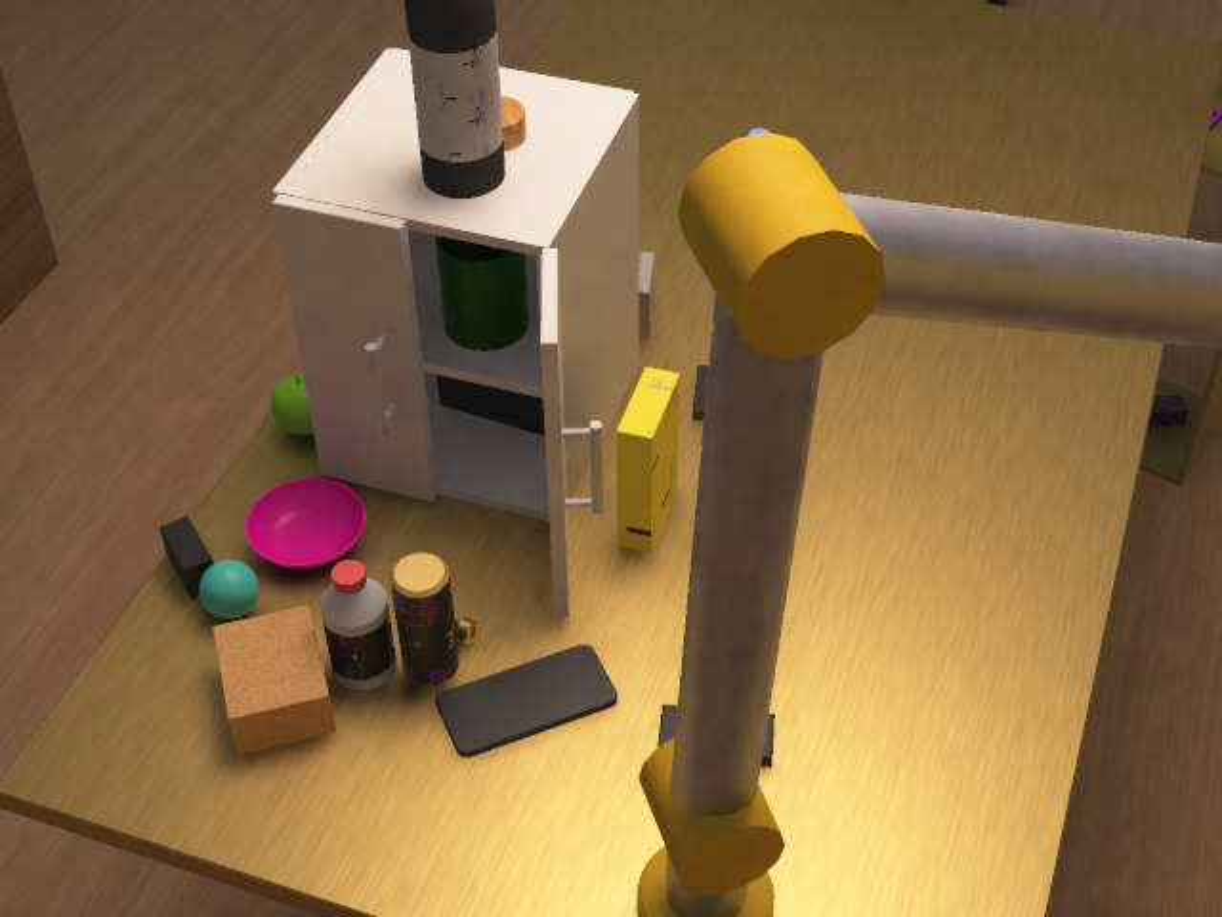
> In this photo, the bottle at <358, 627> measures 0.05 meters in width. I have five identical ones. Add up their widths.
0.25 meters
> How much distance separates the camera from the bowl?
around 1.51 meters
